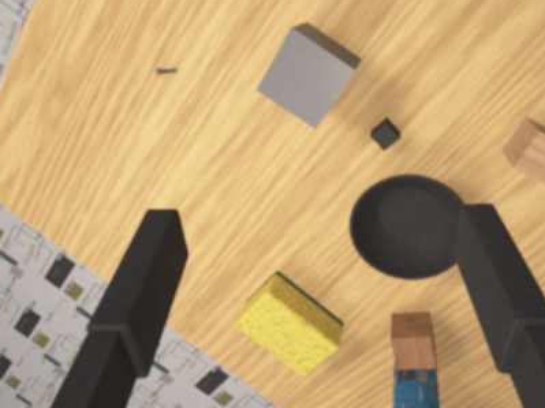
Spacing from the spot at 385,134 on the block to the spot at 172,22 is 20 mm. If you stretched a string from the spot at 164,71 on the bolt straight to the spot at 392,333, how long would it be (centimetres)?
32.2 centimetres
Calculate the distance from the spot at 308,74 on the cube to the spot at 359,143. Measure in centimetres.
9.4 centimetres
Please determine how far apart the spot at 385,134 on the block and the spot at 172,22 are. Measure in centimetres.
I think there's been a mix-up: it looks like 20.5 centimetres, not 20 mm.
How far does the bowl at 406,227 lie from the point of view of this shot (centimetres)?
39.4 centimetres
